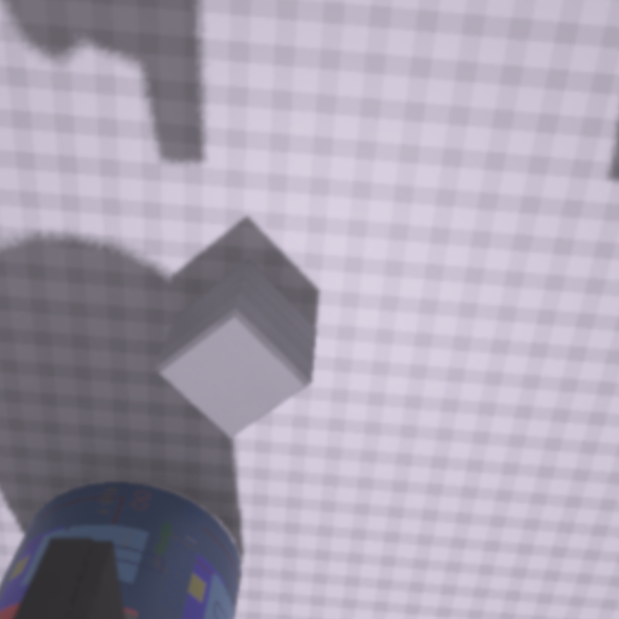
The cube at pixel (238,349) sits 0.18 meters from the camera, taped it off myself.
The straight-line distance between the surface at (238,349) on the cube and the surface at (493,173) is 0.072 meters.
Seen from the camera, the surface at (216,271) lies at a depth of 0.2 meters.
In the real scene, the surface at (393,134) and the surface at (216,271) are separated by 0.056 meters, point to point.
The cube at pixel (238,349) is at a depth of 0.18 meters.
